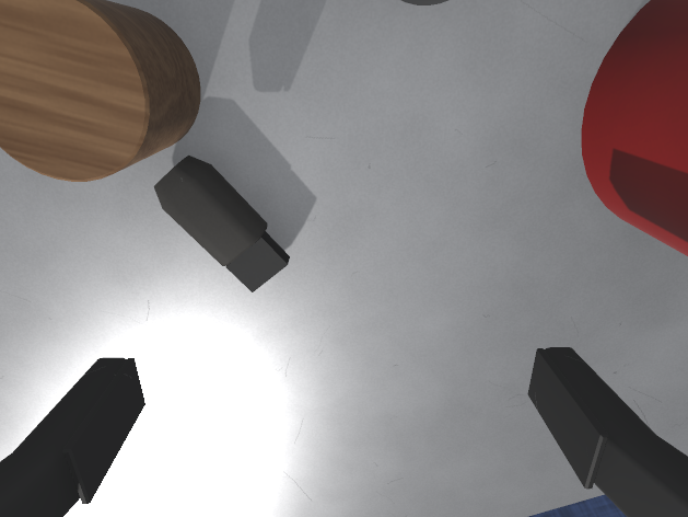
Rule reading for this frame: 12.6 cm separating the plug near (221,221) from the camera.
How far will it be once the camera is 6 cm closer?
6.6 cm
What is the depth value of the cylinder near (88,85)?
8.9 cm
